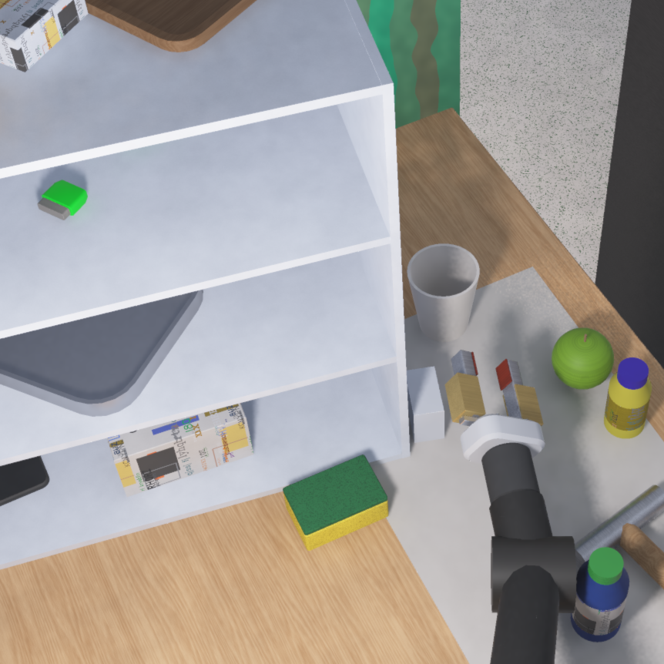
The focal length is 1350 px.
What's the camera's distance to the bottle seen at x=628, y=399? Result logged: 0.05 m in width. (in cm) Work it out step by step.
Real size = 5.0 cm, as given
Opposite edges: (608, 394), (649, 401)
Size in the image = √((649 − 608)² + (401 − 394)²) = 42 px
Distance from the camera = focal length × real size ÷ size in the image = 1350 × 5.0 ÷ 42 = 160.7 cm
